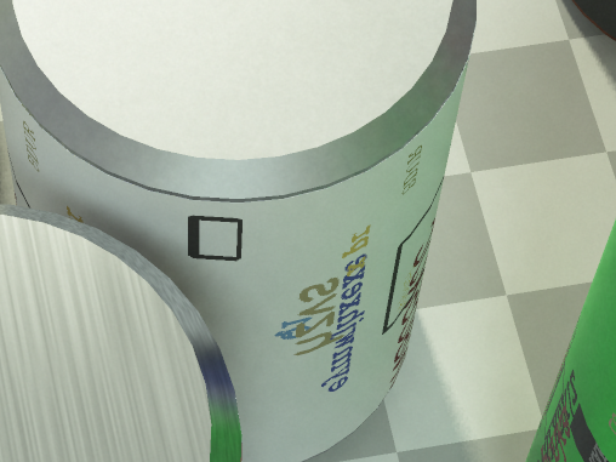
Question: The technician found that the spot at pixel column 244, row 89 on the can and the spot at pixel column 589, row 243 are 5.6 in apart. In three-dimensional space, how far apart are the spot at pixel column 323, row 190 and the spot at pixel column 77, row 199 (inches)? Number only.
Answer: 1.6

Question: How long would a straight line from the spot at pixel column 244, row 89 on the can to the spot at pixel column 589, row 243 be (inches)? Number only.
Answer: 5.6

